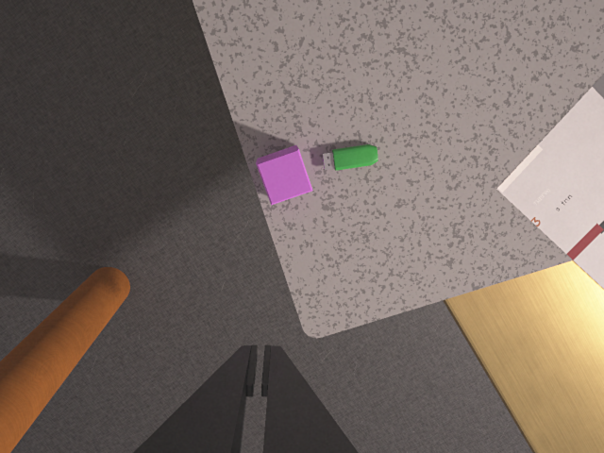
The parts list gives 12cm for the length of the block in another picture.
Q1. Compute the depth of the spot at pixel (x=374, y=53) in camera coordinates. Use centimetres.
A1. Close to 39.3cm.

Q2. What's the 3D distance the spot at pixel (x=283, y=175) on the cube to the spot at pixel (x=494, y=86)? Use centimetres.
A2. About 19.7cm apart.

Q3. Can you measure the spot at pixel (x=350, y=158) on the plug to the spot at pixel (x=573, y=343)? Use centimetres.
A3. Looks like 29.5cm.

